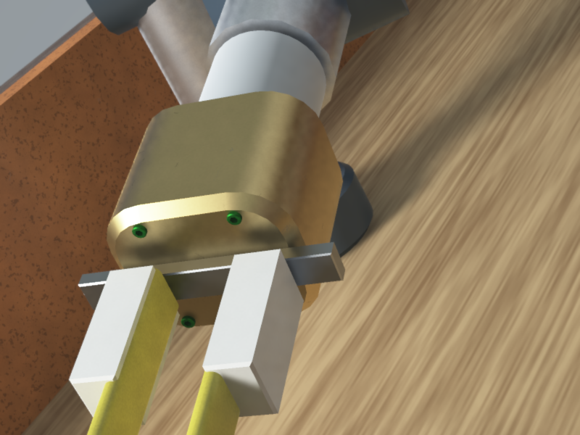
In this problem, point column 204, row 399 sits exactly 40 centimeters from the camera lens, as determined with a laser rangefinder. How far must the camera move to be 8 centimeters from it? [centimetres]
32
